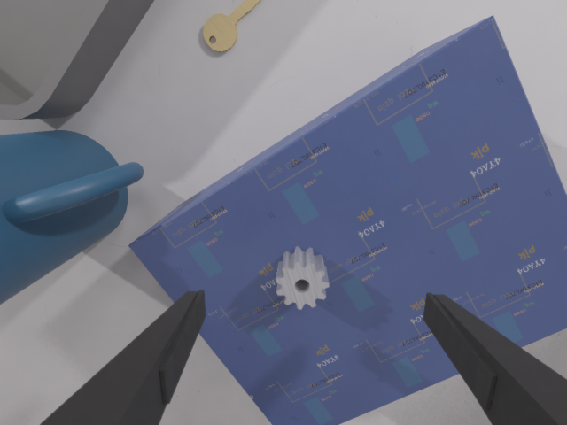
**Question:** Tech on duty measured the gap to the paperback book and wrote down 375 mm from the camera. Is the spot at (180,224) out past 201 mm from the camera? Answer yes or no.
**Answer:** no

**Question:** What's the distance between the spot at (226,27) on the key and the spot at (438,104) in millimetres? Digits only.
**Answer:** 122

